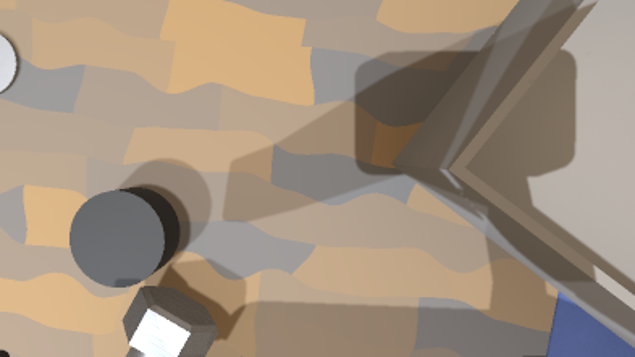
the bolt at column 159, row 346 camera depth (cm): 17
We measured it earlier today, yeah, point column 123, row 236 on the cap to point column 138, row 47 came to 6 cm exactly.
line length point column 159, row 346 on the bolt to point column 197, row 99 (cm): 7
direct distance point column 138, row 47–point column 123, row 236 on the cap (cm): 6
